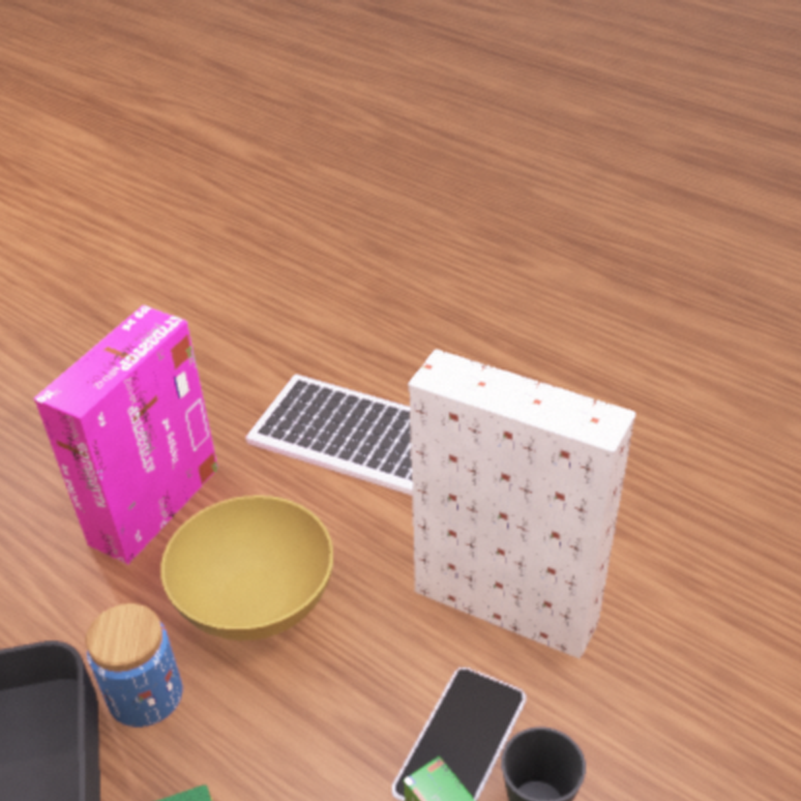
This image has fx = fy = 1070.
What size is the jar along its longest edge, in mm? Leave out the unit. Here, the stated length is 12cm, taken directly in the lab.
120

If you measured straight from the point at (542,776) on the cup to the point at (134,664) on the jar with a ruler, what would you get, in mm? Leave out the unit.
387

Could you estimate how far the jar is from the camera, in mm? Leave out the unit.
974

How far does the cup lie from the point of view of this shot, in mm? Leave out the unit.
983

